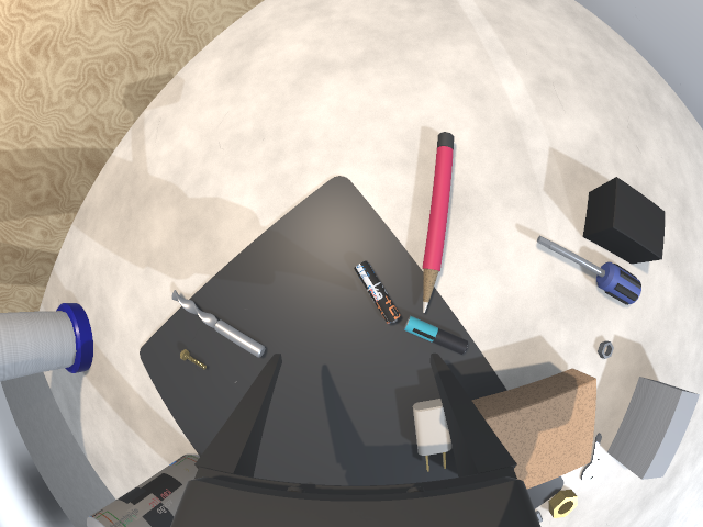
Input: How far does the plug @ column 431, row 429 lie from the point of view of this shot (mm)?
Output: 168 mm
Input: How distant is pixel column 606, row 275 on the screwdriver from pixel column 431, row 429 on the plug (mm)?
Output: 172 mm
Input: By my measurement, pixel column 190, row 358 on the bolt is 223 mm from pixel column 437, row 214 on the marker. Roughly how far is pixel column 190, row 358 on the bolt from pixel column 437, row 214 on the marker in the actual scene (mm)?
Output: 223 mm
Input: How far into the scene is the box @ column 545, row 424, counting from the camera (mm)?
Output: 138 mm
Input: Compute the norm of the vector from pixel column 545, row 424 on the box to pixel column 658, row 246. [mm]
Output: 158 mm
